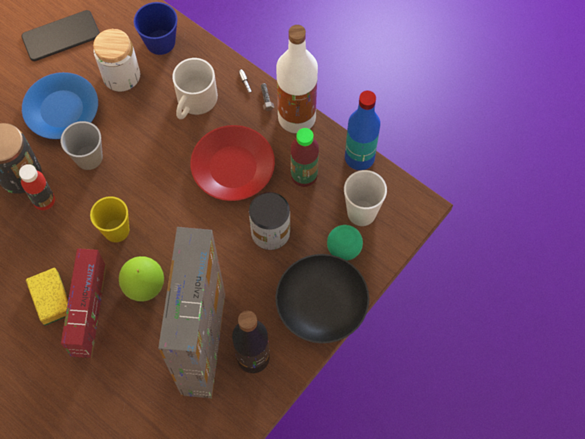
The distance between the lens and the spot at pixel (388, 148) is 9.3 feet.
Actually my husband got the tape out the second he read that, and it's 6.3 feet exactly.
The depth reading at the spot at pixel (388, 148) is 6.3 feet.
